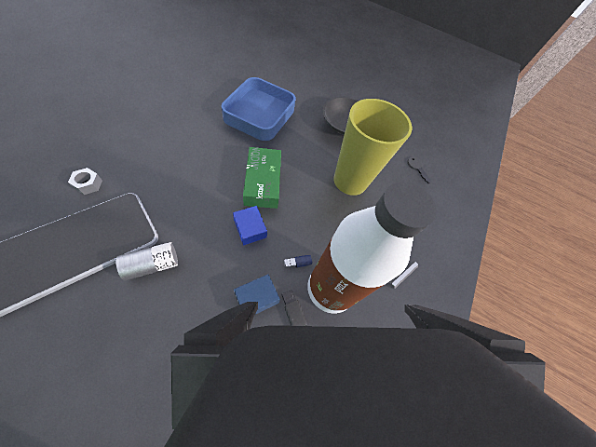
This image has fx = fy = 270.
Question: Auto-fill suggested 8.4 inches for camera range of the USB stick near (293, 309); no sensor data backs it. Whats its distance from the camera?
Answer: 10.9 inches

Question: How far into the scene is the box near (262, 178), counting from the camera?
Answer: 13 inches

